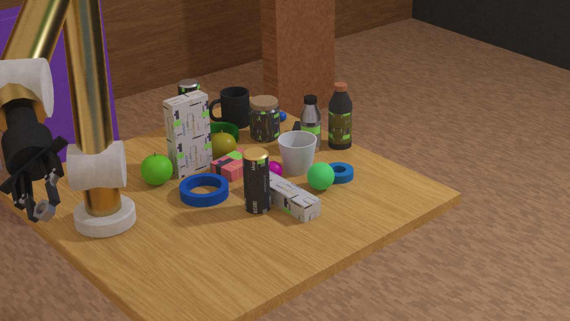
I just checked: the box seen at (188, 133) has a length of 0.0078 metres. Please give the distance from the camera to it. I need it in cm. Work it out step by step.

0.0078 metres can't be right, so I'll go by the picture.
Real size ~ 18.4 cm
Opposite edges: (184, 93), (193, 173)
Apparent size = sqrt((193 - 184)**2 + (173 - 93)**2) = 81 px
Focal length ~ 780 px
Distance from the camera = focal length * real size / apparent size = 780 * 18.4 / 81 = 177.2 cm
